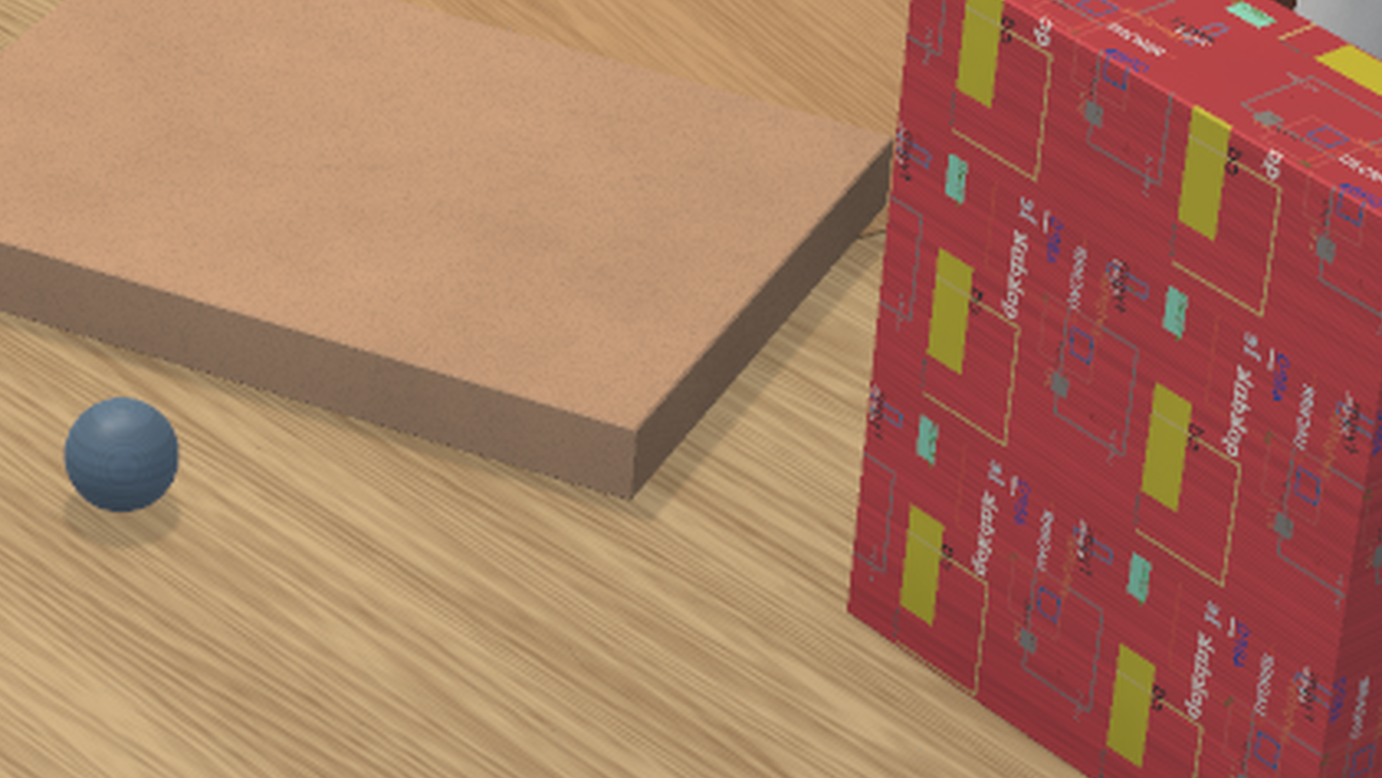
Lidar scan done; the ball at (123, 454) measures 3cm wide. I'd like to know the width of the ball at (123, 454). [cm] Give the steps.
True size ≈ 3.0 cm (given)
Answer: 3.0 cm
